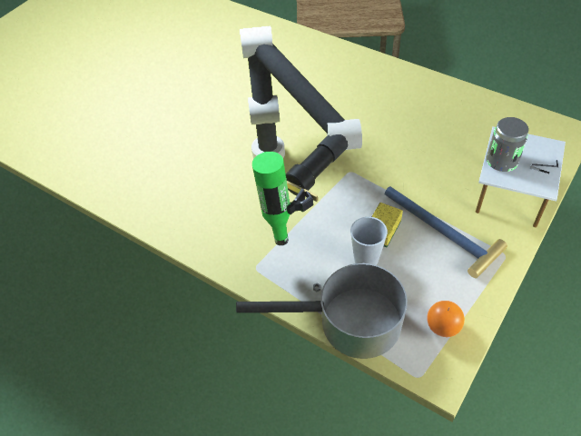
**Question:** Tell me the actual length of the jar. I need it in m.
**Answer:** 0.12

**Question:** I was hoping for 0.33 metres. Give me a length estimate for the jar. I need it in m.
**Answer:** 0.12

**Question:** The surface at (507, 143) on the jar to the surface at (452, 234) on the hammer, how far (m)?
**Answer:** 0.23

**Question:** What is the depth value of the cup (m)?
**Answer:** 1.36

